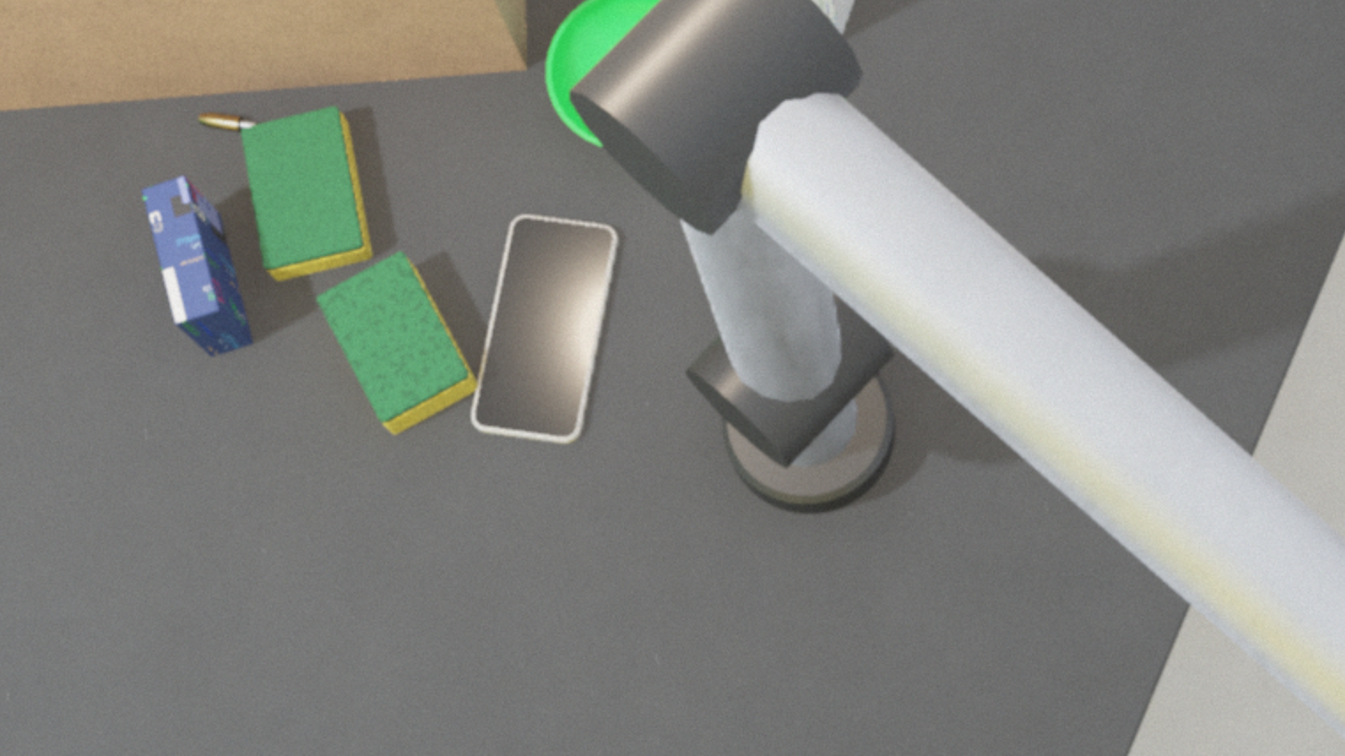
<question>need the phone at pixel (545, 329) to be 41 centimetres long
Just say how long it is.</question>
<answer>Roughly 14 centimetres at its longest.</answer>
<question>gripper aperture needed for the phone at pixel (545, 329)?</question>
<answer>I'd say 7 centimetres.</answer>
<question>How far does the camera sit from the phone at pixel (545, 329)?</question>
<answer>It's roughly 151 centimetres from the lens.</answer>
